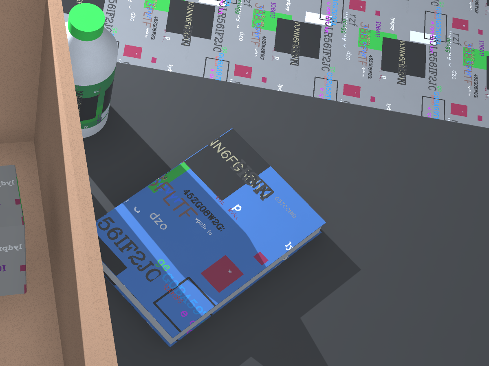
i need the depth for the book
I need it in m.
1.24m

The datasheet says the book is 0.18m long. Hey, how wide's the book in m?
0.12m

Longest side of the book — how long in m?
0.18m

